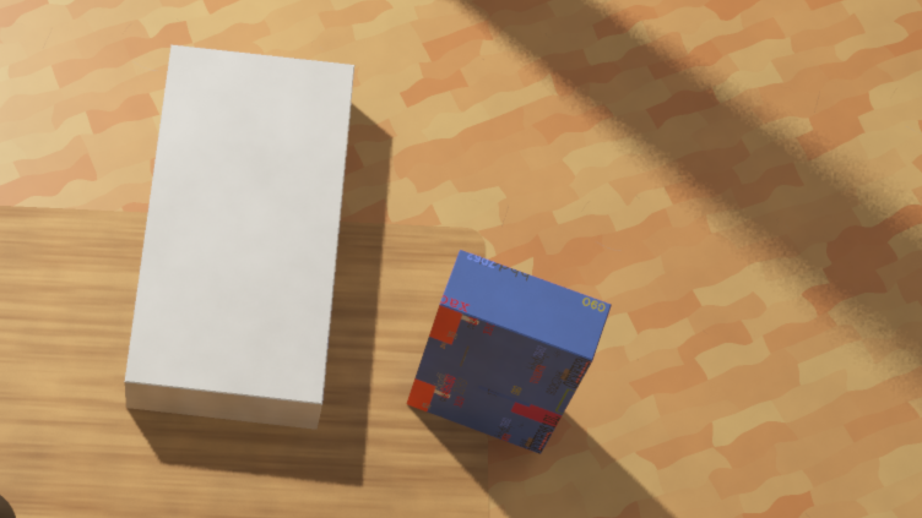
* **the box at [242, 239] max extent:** 25 cm
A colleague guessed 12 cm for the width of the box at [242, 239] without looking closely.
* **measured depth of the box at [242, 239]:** 133 cm
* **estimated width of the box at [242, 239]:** 13 cm
